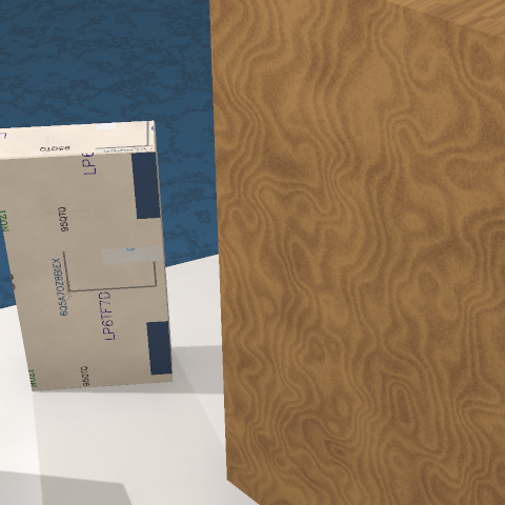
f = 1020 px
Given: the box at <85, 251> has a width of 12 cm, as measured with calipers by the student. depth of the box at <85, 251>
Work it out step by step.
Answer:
Physical span ~ 12.0 cm (given)
Edge pixels: (8, 260), (163, 249)
Apparent span = sqrt((163 - 8)**2 + (260 - 249)**2) = 155 px
Depth = focal length * physical span / apparent span = 1020 * 12.0 / 155 = 79.0 cm
